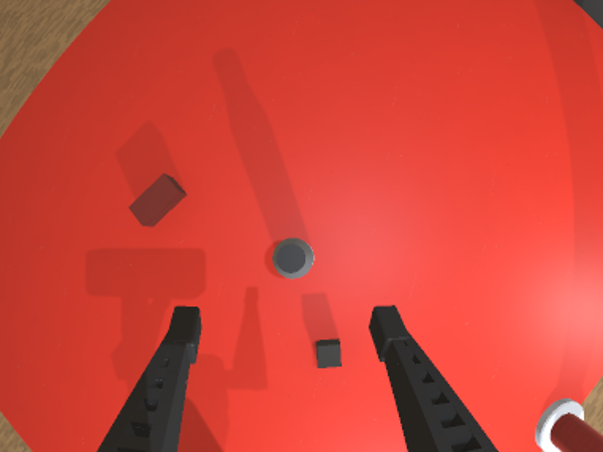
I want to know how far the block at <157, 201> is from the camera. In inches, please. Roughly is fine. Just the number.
18
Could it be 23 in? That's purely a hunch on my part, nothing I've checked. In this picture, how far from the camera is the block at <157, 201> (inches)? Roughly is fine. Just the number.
18
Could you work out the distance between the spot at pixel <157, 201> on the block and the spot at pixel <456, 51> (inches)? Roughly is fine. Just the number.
19
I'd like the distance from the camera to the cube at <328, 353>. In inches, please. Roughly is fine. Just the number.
18
